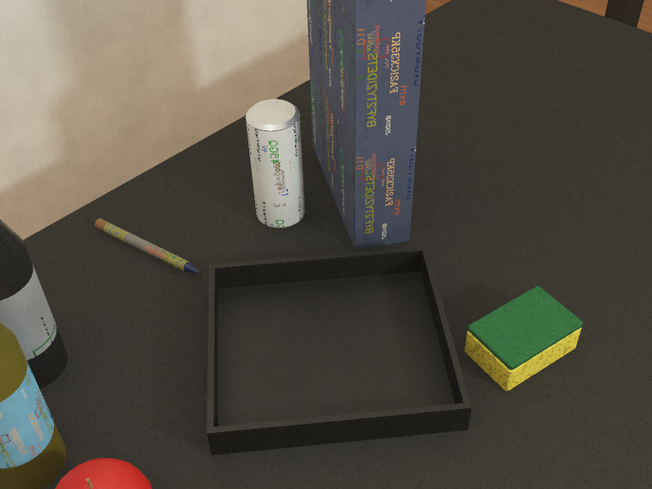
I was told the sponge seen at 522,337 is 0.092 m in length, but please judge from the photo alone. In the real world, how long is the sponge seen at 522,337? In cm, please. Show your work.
Distance from the camera ≈ 70.4 cm
Edges: (478, 364), (566, 308)
Apparent size = √((566 − 478)² + (364 − 308)²) = 104 px
Focal length ≈ 790 px
Physical size = distance from the camera × apparent size / focal length = 70.4 × 104 / 790 = 9.3 cm
